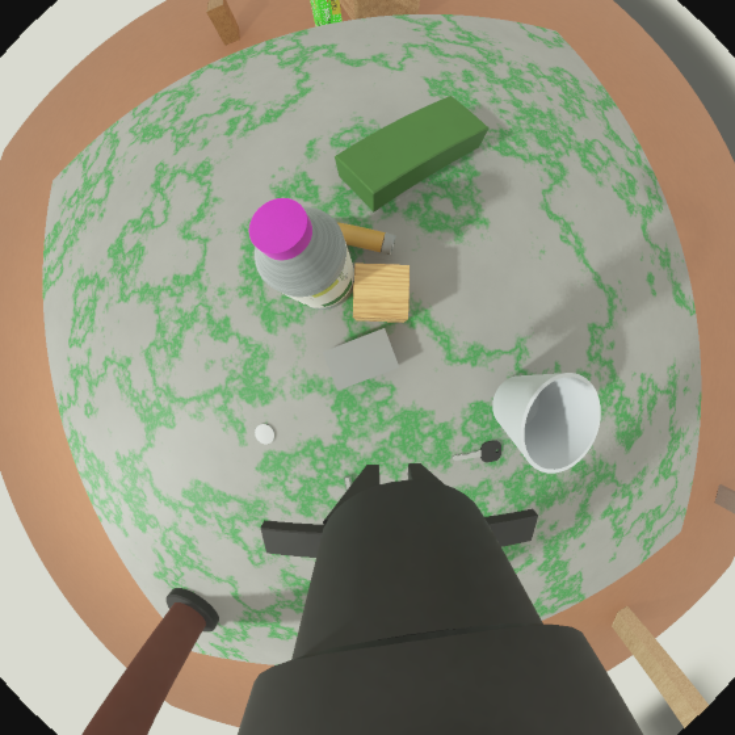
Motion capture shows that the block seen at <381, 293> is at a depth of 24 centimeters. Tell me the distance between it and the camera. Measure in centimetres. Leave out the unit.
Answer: 24
